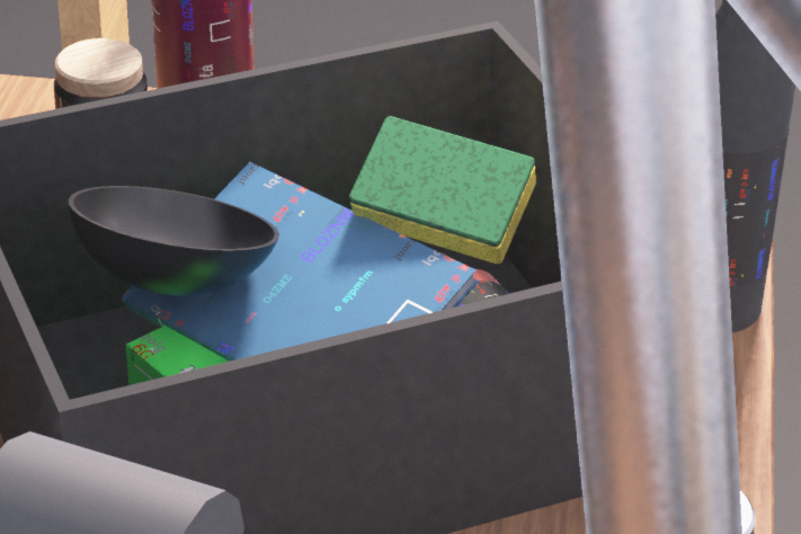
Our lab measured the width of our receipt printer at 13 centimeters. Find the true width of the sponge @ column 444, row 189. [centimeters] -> That'd be about 7 centimeters.
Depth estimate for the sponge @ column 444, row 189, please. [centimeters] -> Approximately 135 centimeters.
